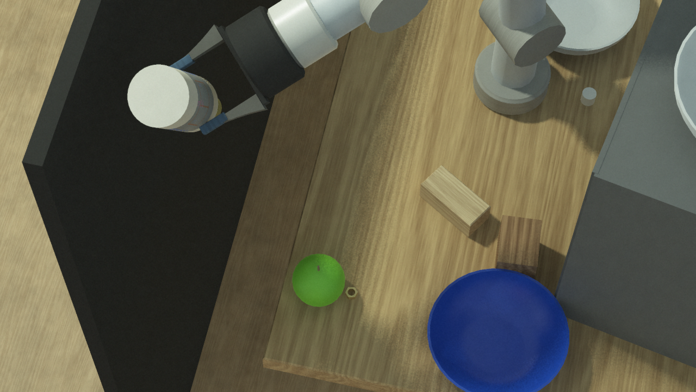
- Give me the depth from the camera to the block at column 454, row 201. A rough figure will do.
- 1.9 m from the camera.
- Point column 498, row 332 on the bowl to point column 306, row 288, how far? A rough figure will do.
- ~0.2 m
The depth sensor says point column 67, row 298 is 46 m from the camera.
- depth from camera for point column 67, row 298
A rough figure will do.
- That 46 m doesn't fit this picture. I'd estimate 2.7 m.
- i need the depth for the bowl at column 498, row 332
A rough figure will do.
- It's about 1.9 m away.
